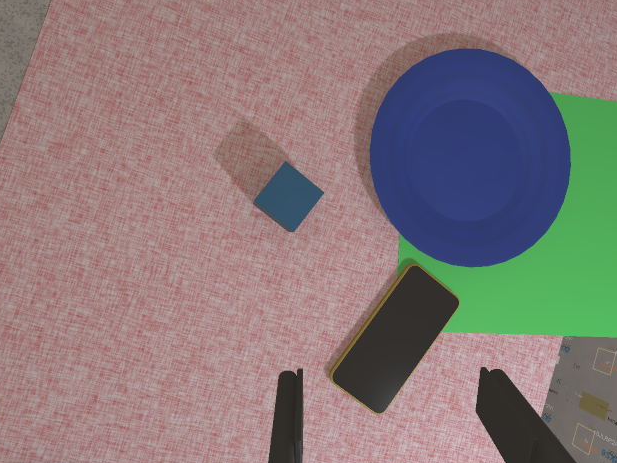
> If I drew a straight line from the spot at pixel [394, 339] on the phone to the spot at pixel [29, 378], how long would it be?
The distance is about 35.6 centimetres.
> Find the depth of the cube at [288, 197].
Somewhere near 36.3 centimetres.
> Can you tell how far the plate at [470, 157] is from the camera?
The camera is 43.8 centimetres from the plate at [470, 157].
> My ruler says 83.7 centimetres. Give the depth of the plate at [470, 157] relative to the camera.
The camera is 83.7 centimetres from the plate at [470, 157].
